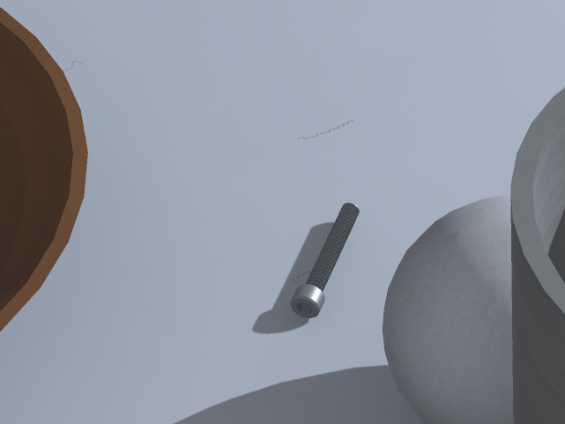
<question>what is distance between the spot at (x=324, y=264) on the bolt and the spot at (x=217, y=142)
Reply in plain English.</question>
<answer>Straight-line distance, the spot at (x=324, y=264) on the bolt to the spot at (x=217, y=142): 0.048 m.</answer>
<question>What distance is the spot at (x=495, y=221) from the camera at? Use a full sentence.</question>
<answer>In camera coordinates, the spot at (x=495, y=221) has a depth of 0.369 m.</answer>
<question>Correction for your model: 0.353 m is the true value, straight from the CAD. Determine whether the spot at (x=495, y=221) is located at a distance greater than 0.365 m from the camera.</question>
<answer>Nope.</answer>
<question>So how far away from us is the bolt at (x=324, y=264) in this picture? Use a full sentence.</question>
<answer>The z-distance from the camera to the bolt at (x=324, y=264) is 0.403 m.</answer>
